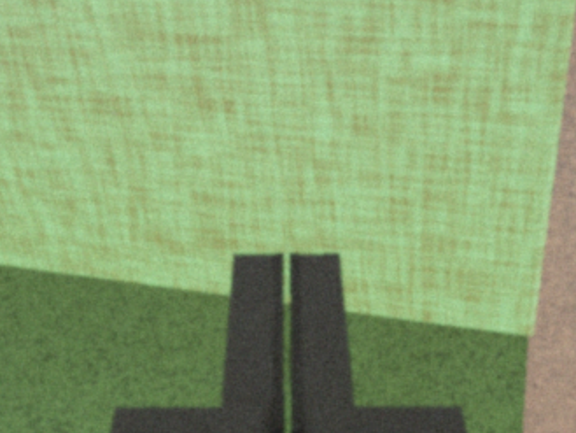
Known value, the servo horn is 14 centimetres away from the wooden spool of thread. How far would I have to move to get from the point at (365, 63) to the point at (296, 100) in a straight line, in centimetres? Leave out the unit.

3.1

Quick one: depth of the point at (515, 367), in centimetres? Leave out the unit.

69.6

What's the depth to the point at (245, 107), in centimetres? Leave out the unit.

33.4

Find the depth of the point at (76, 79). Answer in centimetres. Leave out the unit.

34.7

